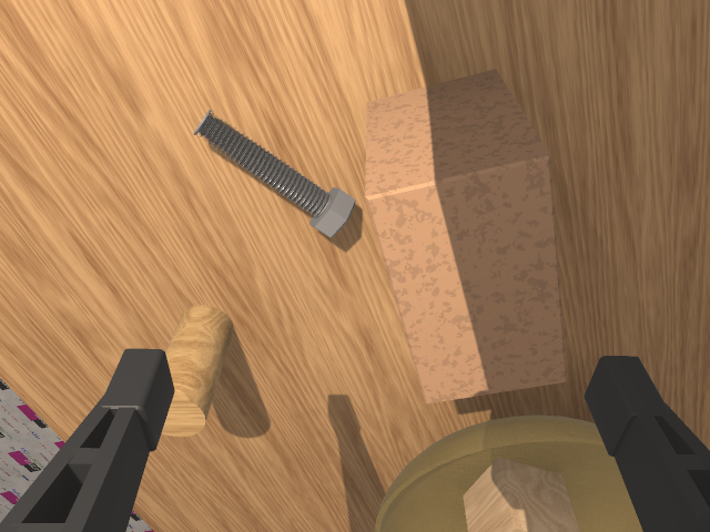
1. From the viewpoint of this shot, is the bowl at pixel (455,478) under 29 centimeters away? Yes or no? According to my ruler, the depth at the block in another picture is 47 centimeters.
no
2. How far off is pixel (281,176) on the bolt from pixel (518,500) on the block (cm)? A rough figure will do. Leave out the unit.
23
